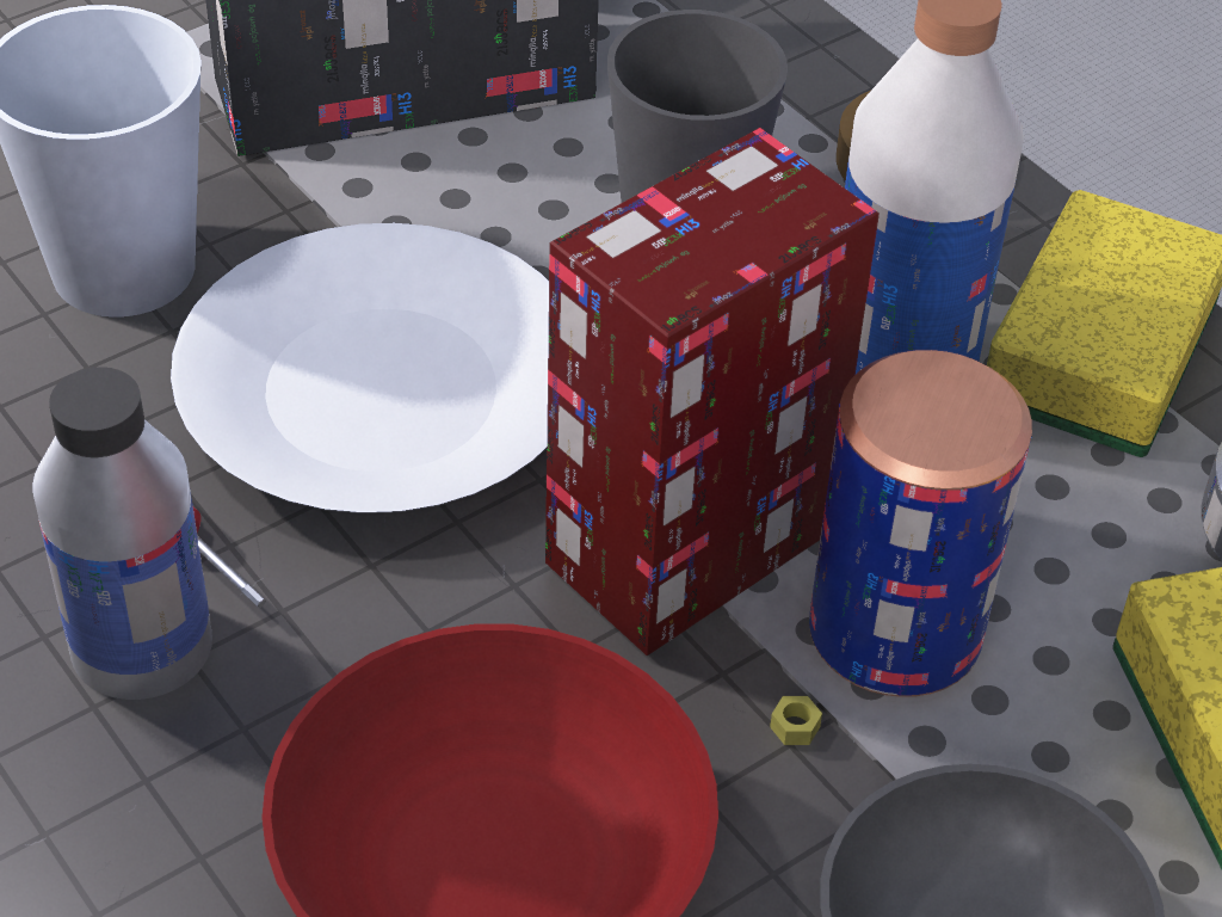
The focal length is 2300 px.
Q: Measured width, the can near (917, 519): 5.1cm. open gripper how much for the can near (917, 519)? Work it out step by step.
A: Actual span = 5.1 cm (given)
So the width is 5.1 cm.
